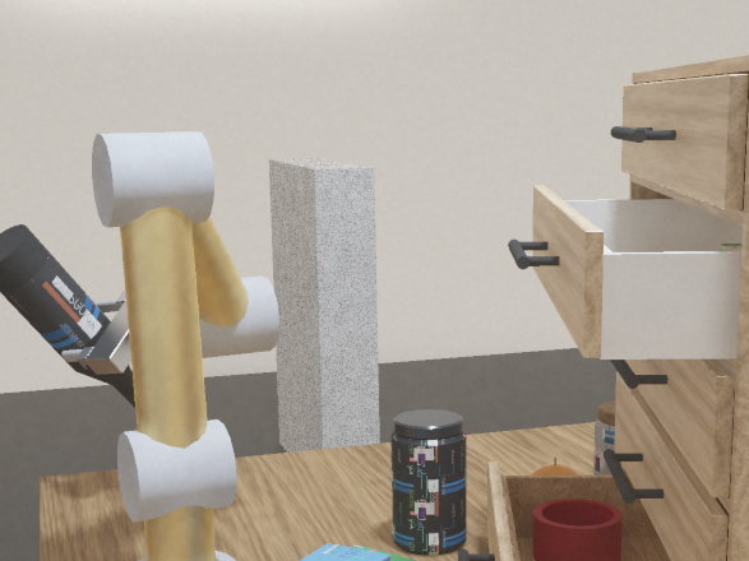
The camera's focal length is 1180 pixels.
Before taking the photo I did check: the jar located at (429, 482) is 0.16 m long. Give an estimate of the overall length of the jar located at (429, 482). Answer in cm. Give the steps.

True span = 16.0 cm (from the question)
Answer: 16.0 cm
